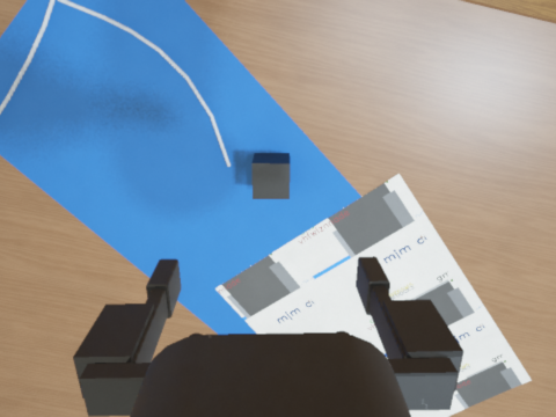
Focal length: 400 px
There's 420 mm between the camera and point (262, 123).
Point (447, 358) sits 128 mm from the camera.
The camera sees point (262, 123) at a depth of 420 mm.
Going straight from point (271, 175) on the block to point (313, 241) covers 112 mm.
